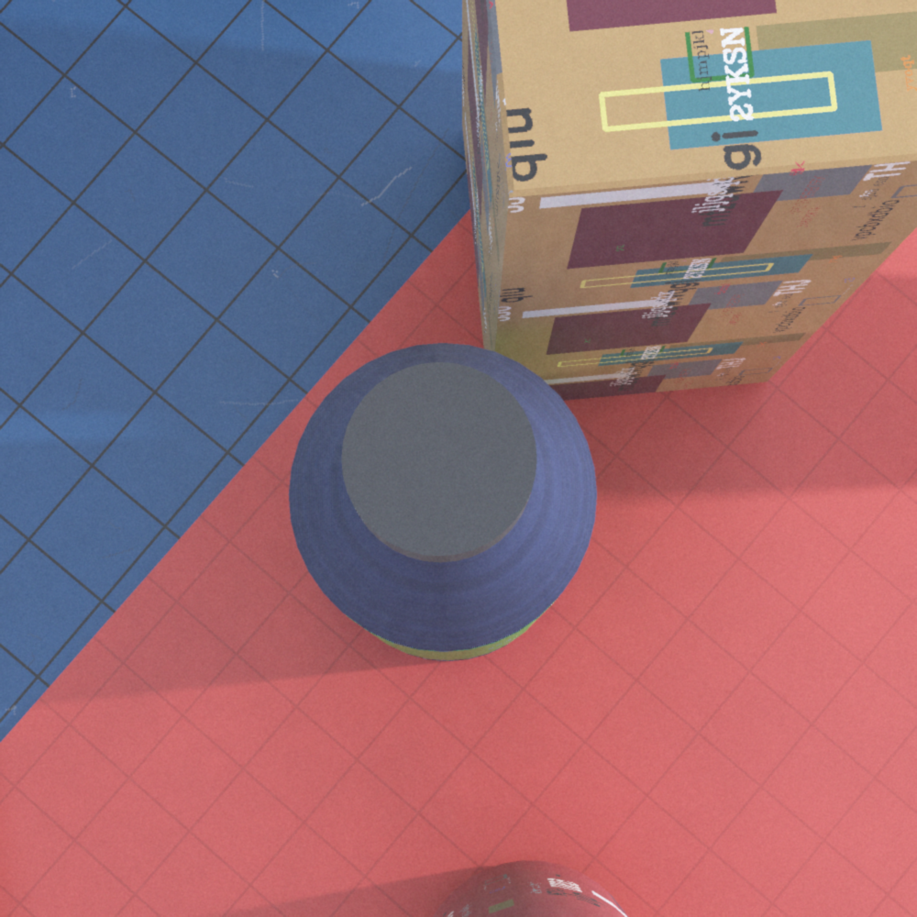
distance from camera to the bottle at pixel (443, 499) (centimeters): 26.8
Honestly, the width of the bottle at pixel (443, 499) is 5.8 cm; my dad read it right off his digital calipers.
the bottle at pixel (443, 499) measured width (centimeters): 5.8
